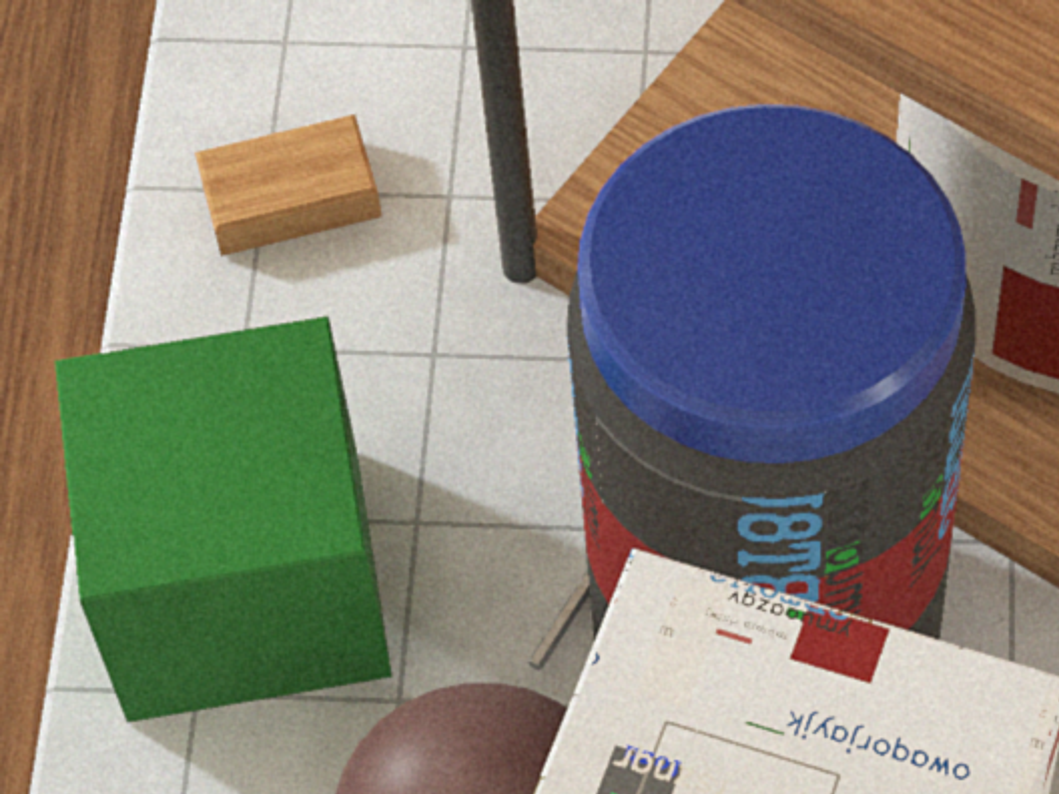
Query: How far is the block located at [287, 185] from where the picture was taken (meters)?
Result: It's roughly 0.689 m from the lens.
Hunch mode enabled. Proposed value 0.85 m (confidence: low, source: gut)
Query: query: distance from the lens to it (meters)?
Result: I'd estimate 0.689 m.
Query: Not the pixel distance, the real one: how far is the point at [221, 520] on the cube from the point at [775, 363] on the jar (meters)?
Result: About 0.136 m.
